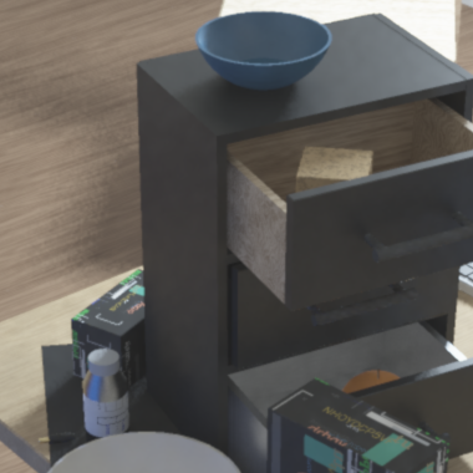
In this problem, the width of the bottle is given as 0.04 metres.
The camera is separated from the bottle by 1.61 metres.
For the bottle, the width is 0.04 metres.
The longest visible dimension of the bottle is 0.08 metres.
